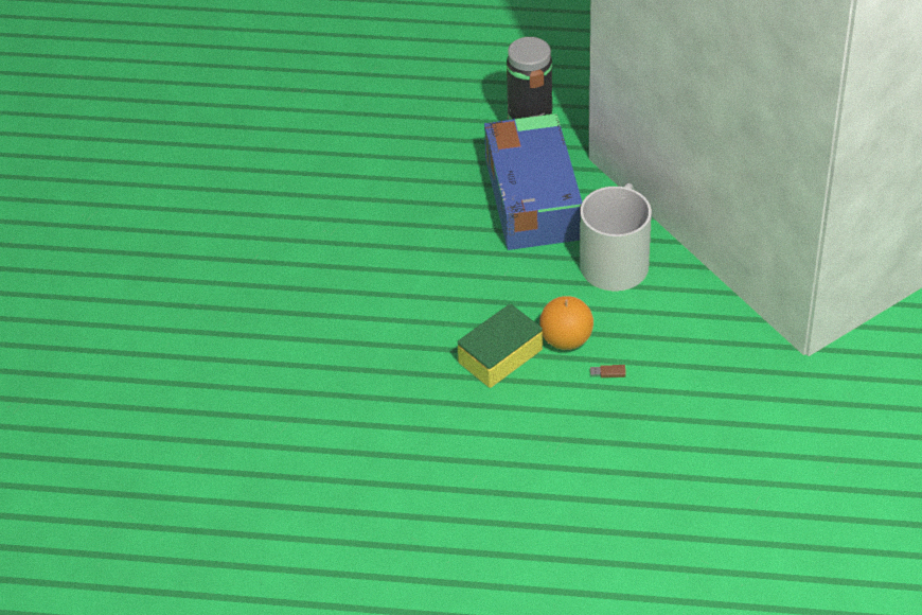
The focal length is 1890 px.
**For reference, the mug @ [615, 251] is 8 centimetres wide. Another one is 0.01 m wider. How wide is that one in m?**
That would be 0.09 m.

